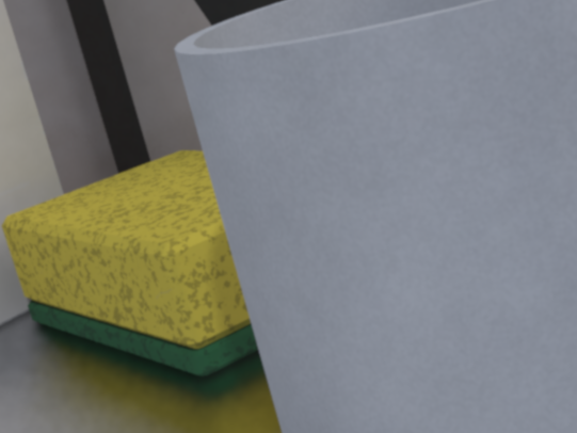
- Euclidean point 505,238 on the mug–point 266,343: 0.049 meters
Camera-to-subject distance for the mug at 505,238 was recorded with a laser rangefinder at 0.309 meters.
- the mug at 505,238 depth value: 0.309 meters
